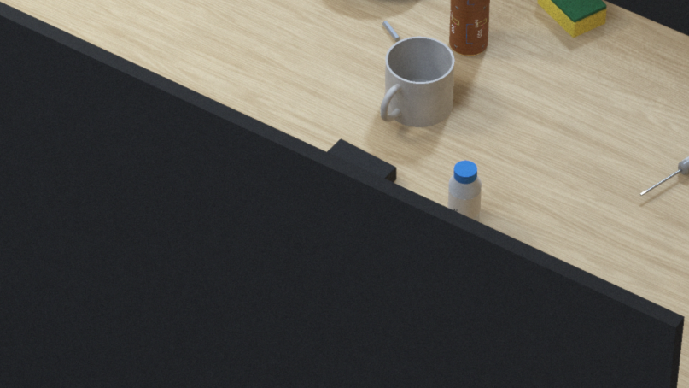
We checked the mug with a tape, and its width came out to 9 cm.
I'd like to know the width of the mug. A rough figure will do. 9 cm.
